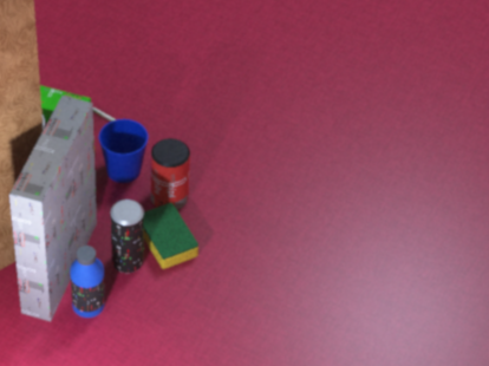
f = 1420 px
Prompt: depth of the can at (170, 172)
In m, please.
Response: 2.38 meters

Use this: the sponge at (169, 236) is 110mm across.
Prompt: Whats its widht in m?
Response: 0.11 meters

